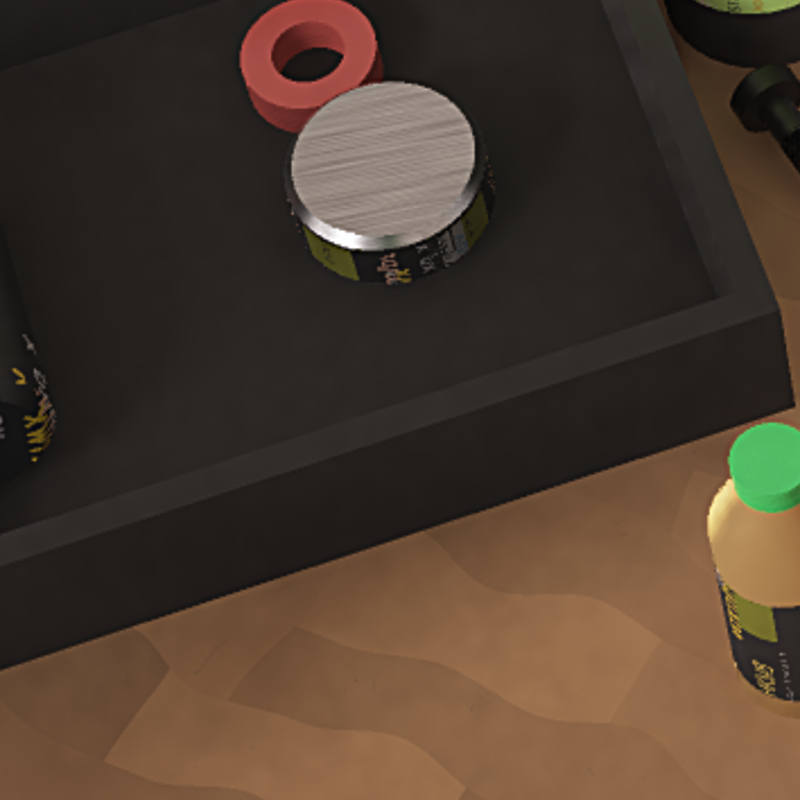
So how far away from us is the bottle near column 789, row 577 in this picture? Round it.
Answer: 152 centimetres
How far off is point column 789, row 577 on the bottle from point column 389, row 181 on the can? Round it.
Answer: 30 centimetres
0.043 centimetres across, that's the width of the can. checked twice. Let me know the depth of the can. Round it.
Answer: 172 centimetres
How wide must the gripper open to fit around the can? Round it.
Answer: Roughly 8 centimetres. The 0.043 centimetres figure must have the wrong number or unit.
